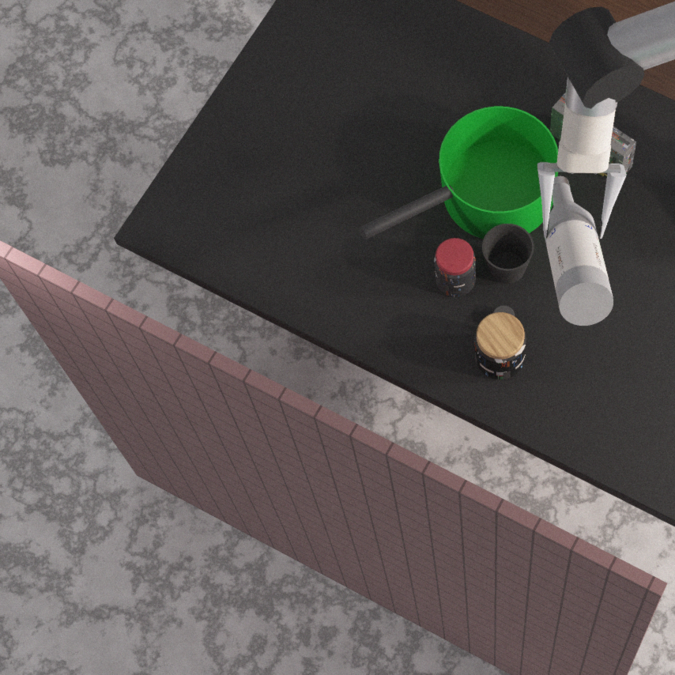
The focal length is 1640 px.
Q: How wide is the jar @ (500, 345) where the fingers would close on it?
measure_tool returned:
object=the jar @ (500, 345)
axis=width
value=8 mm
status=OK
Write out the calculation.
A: 8 mm can't be right, so I'll go by the picture.
Depth ~ 262.4 cm
Opposite edges: (475, 345), (525, 345)
Span in the image = 525 - 475 = 50 px
Physical span = depth * span in the image / focal length = 262.4 * 50 / 1640 = 8.0 cm
